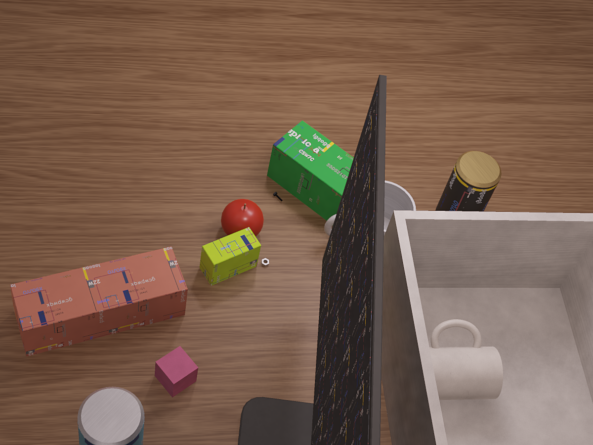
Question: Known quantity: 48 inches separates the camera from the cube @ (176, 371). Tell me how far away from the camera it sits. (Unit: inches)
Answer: 48

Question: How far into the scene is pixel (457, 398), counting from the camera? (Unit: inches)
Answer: 49.7

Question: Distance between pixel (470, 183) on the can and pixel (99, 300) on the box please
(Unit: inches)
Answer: 20.8

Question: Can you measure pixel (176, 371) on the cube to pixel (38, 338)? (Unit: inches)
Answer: 6.9

